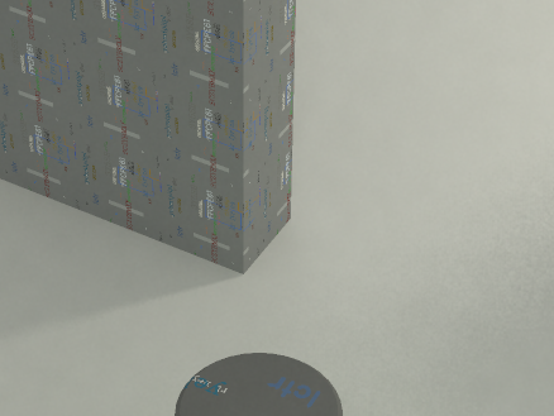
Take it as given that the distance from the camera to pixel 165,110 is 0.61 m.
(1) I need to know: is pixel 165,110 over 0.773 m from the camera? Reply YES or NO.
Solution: NO.
